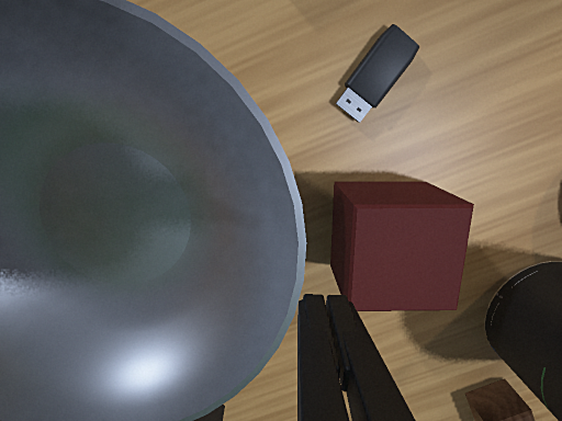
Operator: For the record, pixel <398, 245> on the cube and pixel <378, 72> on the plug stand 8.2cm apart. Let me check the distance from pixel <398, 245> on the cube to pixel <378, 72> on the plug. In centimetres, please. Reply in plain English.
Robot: I get 8.2cm.
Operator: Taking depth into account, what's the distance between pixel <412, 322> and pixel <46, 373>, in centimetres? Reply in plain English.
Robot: It comes to 20.6cm.
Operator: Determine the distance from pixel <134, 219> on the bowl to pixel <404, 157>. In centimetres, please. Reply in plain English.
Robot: Straight line: 14.8cm.
